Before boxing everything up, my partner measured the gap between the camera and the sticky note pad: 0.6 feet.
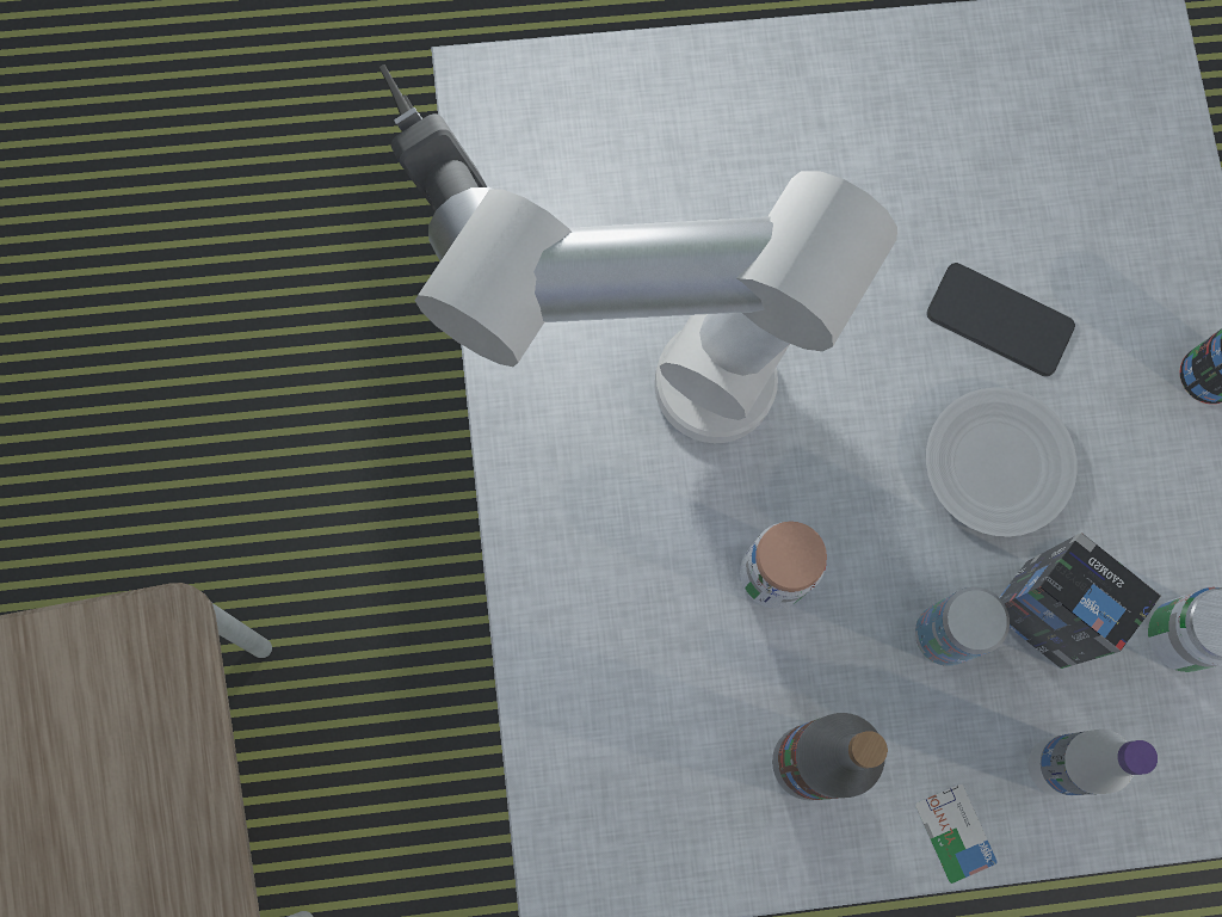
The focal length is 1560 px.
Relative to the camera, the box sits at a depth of 4.8 feet.
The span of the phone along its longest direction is 0.5 feet.
